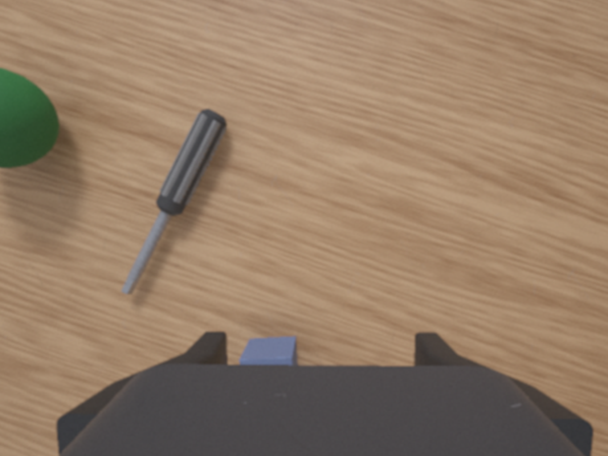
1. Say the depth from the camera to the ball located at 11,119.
190 millimeters
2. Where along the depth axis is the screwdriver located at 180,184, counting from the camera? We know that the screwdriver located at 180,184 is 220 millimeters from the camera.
220 millimeters
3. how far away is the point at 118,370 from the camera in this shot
252 millimeters
